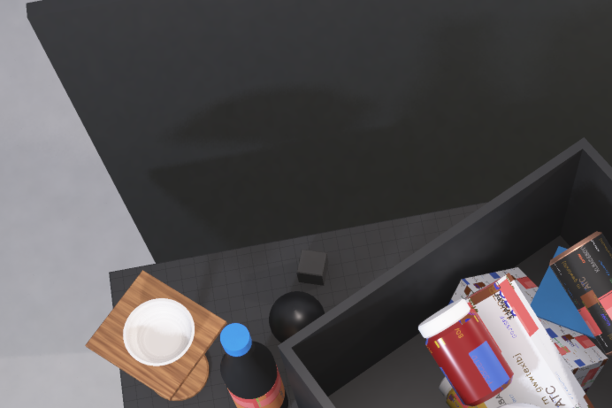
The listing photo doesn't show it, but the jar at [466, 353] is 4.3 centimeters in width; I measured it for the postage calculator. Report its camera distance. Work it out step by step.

Physical span ~ 4.3 cm (your figure)
Opposite edges: (441, 369), (491, 338)
Span in the image = sqrt((491 - 441)**2 + (369 - 338)**2) = 59 px
Focal length ~ 1160 px
Distance from the camera = focal length * physical span / span in the image = 1160 * 4.3 / 59 = 84.5 cm
